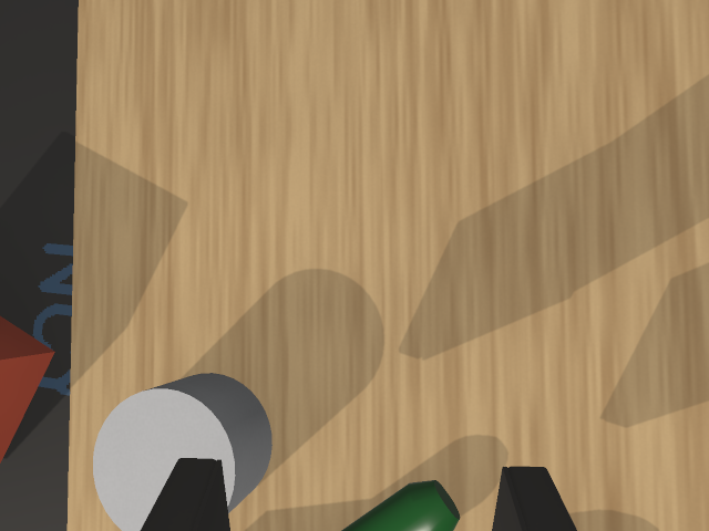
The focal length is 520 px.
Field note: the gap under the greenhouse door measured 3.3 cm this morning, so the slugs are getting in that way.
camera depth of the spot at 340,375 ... 14.3 cm.
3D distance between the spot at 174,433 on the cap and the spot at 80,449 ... 5.4 cm.
